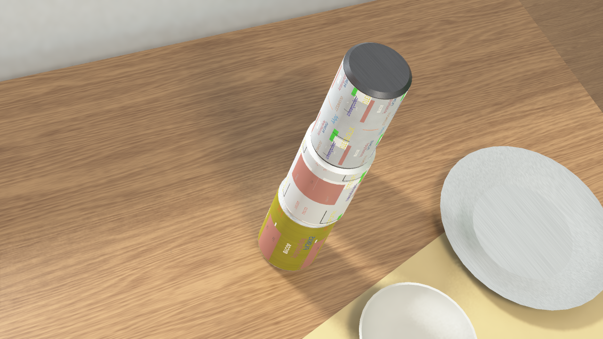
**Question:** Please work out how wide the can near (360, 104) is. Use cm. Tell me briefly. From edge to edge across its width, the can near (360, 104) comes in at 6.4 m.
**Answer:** Roughly 6.4cm. The 6.4 m figure must have the wrong number or unit.

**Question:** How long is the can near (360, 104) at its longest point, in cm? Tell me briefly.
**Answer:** 13.1cm end to end.

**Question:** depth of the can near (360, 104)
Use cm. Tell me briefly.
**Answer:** The can near (360, 104) sits about 87.1cm away.

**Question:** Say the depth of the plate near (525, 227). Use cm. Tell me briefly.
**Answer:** The plate near (525, 227) sits about 125cm away.

